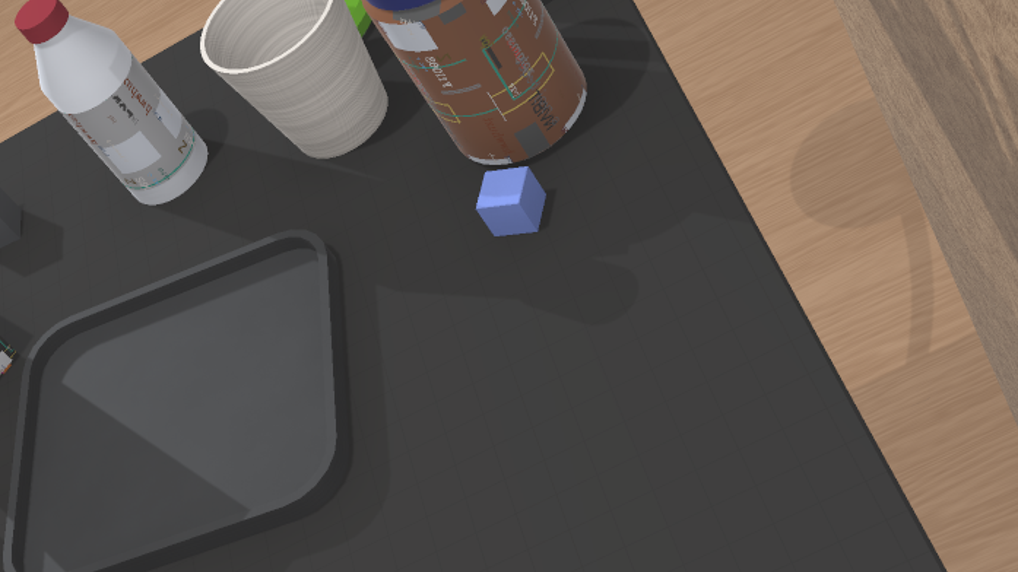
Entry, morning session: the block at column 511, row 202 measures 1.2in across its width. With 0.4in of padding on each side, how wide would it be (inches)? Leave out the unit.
2
